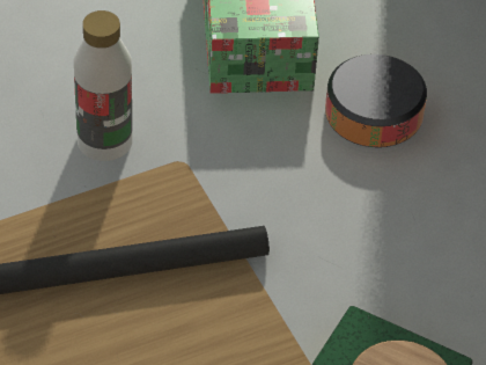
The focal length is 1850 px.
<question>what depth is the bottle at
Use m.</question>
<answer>1.51</answer>
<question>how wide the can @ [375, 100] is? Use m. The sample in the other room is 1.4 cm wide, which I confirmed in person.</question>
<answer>0.08</answer>
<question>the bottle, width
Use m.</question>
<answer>0.05</answer>
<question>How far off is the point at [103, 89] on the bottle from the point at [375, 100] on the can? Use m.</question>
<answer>0.24</answer>
